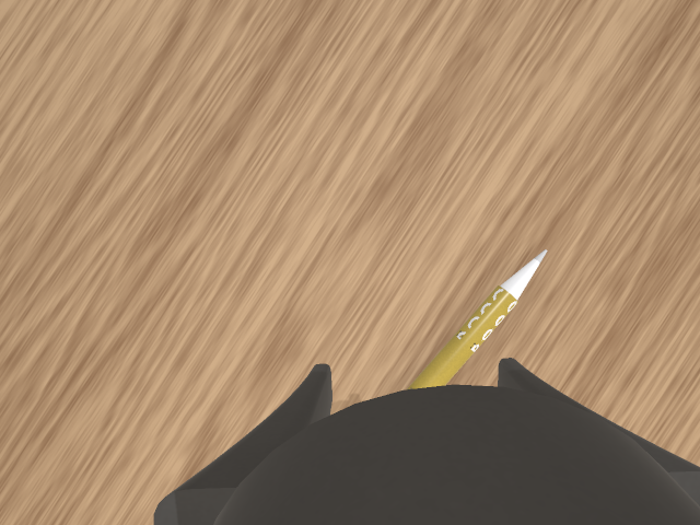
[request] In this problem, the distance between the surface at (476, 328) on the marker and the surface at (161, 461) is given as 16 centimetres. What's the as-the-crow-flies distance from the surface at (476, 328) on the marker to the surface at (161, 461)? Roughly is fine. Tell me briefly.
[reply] No need to estimate: it's 16 centimetres.
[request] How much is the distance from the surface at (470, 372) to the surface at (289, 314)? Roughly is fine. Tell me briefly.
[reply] Straight line: 9 centimetres.
